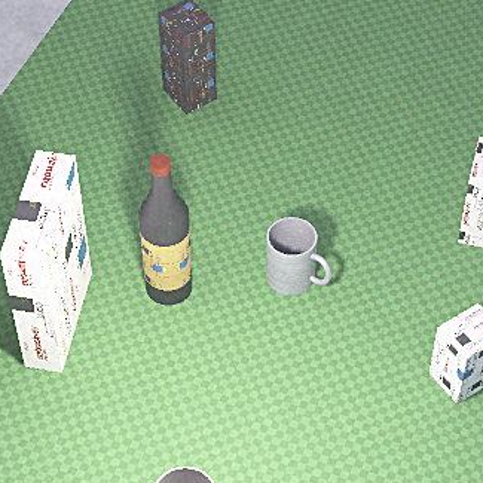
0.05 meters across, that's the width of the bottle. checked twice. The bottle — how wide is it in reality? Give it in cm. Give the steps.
Physical size ≈ 5.0 cm (your figure)
So the width is 5.0 cm.
